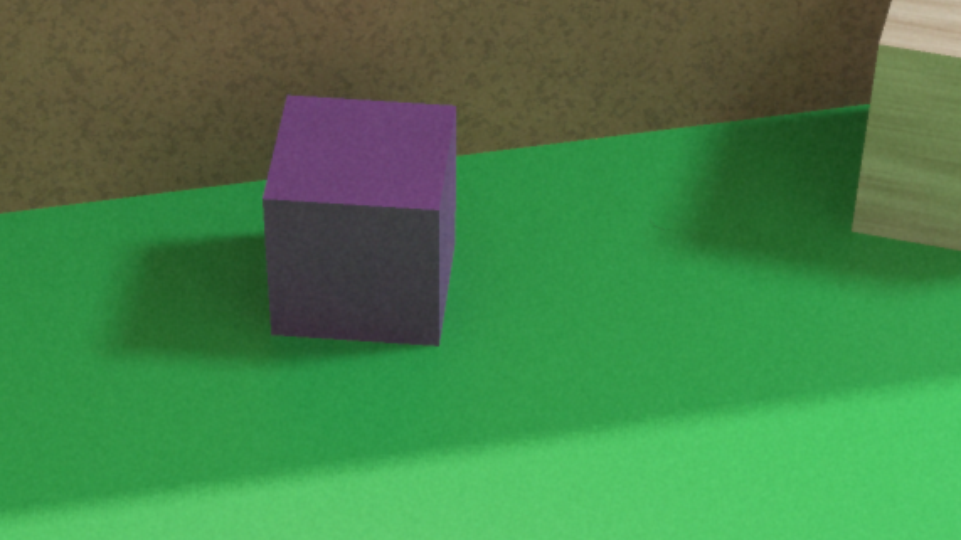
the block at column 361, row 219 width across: 3.8 cm.
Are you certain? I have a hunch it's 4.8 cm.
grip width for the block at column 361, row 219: 3.8 cm.
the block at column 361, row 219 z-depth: 47.7 cm.
